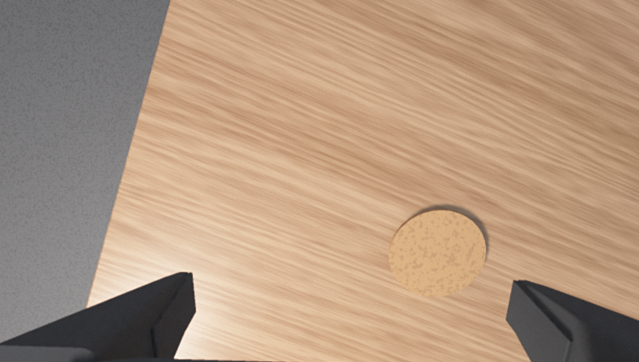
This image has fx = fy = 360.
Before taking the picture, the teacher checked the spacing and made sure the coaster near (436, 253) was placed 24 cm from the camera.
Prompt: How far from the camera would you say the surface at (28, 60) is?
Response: approximately 68.9 cm

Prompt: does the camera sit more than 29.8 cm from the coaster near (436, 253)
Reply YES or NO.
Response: NO

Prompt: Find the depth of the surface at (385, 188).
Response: approximately 23.2 cm

